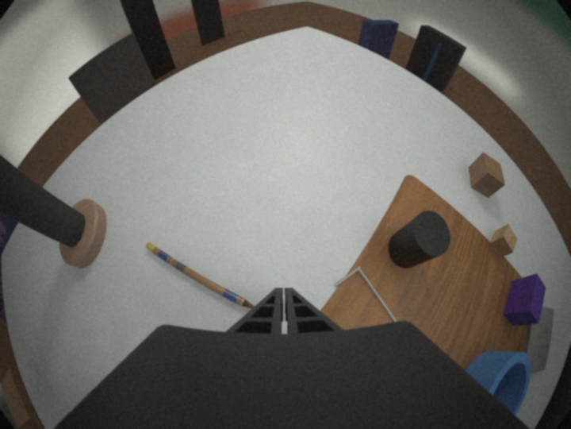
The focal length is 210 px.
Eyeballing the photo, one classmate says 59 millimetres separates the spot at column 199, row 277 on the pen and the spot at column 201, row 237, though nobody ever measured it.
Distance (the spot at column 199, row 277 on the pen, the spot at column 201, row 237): 40 millimetres
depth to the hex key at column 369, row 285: 171 millimetres
